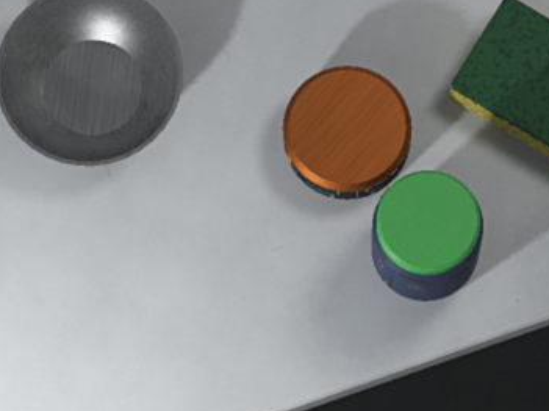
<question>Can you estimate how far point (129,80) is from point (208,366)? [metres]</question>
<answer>Roughly 0.2 metres.</answer>
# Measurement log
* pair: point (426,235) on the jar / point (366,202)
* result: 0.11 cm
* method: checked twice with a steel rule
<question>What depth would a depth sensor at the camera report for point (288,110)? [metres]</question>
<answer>2.14 metres.</answer>
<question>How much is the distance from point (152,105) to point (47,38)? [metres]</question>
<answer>It's about 0.08 metres.</answer>
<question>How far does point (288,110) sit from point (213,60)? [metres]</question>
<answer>The distance is about 0.07 metres.</answer>
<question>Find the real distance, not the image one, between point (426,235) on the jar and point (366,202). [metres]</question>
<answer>That 0.11 cm doesn't fit this picture. I'd estimate 0.11 metres.</answer>
